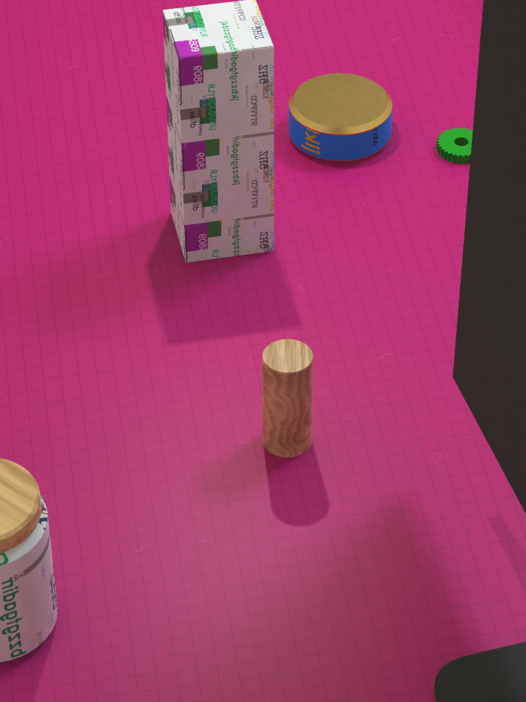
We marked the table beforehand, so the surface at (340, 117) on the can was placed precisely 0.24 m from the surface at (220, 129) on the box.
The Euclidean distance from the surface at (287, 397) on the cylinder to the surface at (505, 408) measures 0.22 m.
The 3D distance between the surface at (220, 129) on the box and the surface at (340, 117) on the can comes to 0.24 m.
